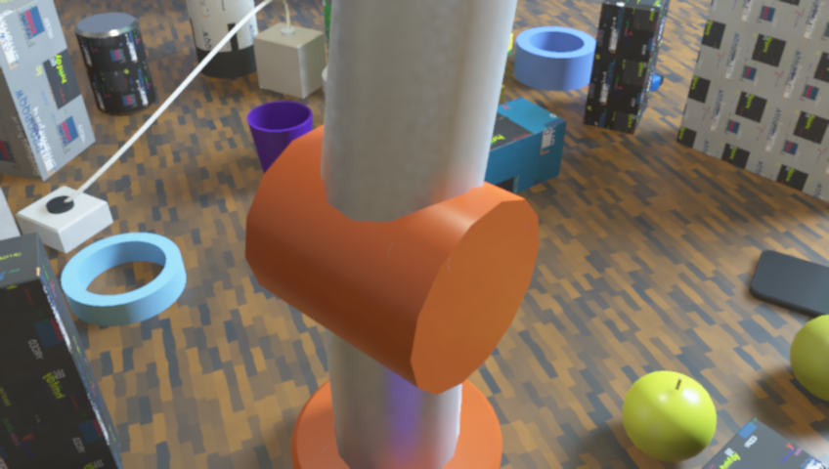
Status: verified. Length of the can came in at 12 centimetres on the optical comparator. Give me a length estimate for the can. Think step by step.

Real size = 12.0 cm (as stated)
Answer: 12.0 cm
